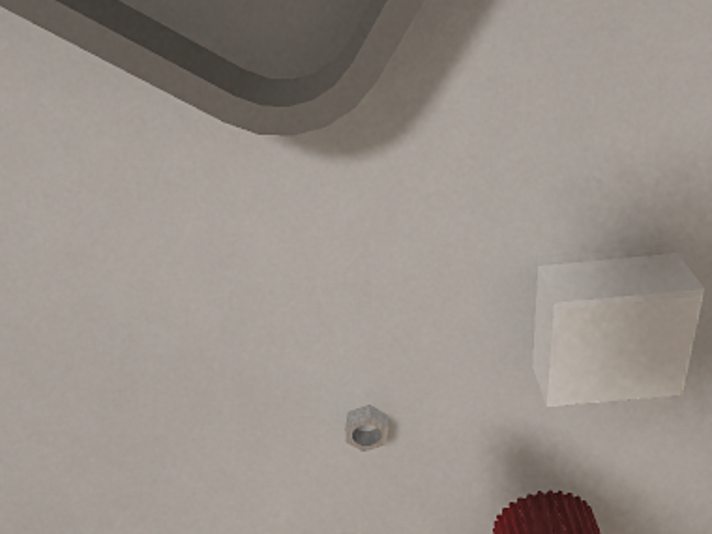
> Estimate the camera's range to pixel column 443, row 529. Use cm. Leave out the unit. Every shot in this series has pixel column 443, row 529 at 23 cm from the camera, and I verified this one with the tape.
23
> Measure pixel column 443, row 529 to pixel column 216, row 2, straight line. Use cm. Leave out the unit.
17
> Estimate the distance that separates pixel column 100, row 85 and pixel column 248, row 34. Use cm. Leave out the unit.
3
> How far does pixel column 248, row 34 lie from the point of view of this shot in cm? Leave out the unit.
15
